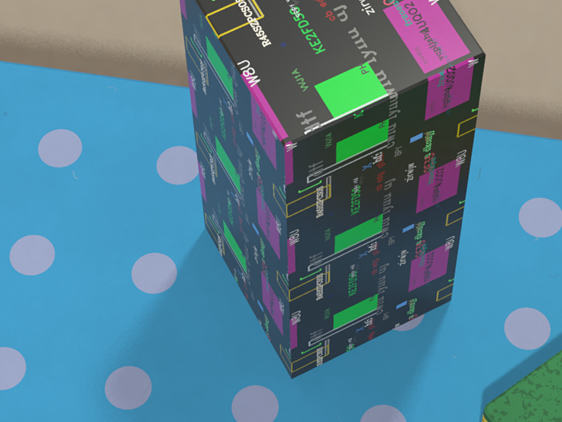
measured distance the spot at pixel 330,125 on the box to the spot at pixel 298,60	25 millimetres
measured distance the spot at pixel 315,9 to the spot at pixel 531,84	776 millimetres
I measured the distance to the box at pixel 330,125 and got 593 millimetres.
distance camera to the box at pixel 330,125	593 millimetres
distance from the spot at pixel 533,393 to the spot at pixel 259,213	124 millimetres
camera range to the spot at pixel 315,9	612 millimetres
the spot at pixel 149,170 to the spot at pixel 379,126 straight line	204 millimetres
